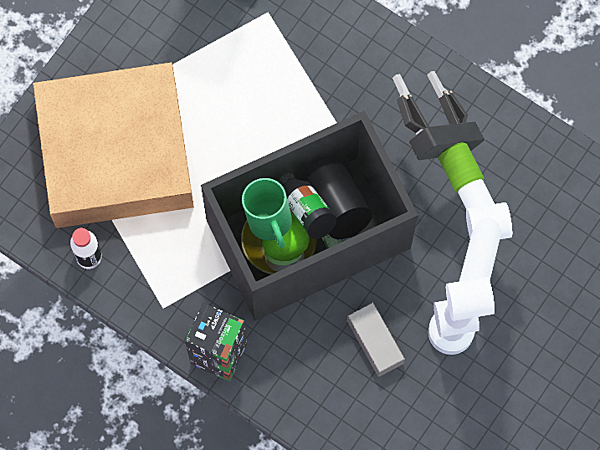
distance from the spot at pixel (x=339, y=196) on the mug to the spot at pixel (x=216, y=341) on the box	32 centimeters.
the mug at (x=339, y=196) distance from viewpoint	341 centimeters.
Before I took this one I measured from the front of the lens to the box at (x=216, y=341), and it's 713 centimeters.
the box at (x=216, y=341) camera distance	713 centimeters.
